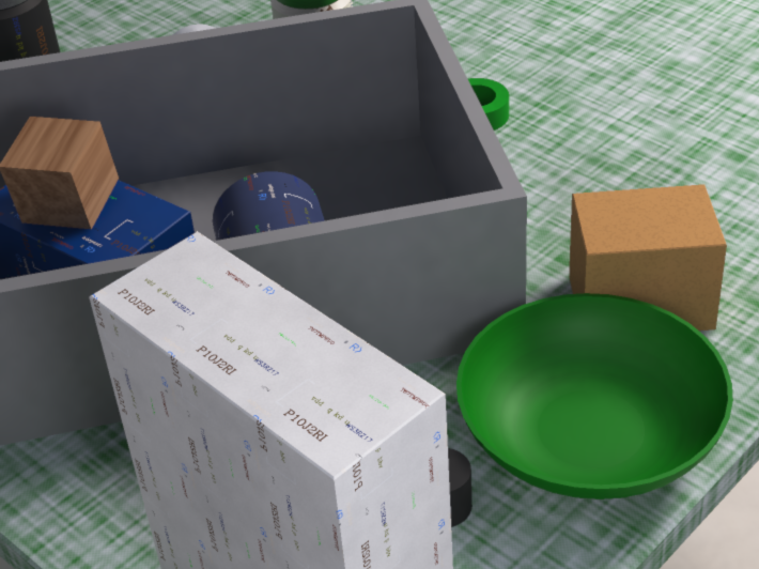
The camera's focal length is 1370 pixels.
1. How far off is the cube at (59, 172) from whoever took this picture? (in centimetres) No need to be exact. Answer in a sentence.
The depth of the cube at (59, 172) is 87 centimetres.
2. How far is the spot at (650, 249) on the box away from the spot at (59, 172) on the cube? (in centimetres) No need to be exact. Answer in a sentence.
The spot at (650, 249) on the box and the spot at (59, 172) on the cube are 38 centimetres apart.
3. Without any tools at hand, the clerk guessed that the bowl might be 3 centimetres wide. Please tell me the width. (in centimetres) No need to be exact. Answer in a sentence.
The width across the bowl works out to 16 centimetres.
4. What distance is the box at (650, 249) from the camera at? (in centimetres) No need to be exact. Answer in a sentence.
The z-distance from the camera to the box at (650, 249) is 86 centimetres.
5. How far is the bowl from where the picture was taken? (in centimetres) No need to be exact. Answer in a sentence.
Along the camera's viewing axis, the bowl is 86 centimetres out.
